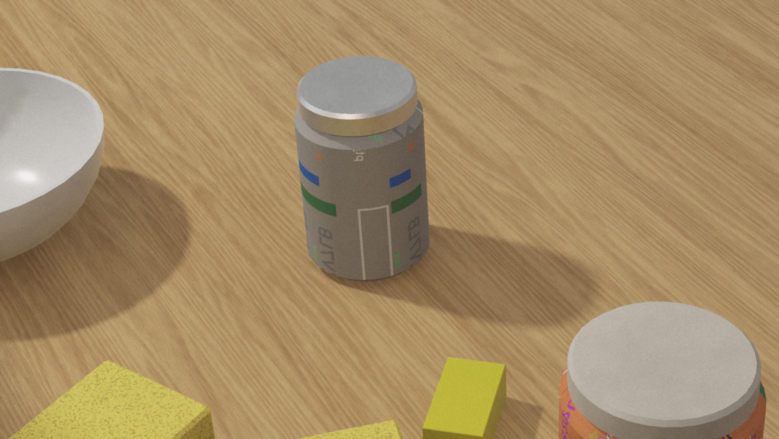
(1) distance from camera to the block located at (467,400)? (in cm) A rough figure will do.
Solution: 83 cm.
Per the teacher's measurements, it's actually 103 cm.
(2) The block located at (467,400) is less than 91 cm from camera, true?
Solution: No.
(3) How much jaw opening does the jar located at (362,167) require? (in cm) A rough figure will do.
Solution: 9 cm.
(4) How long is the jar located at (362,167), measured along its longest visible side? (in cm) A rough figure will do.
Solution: 16 cm.
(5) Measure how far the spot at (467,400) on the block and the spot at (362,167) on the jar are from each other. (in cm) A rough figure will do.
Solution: 19 cm.
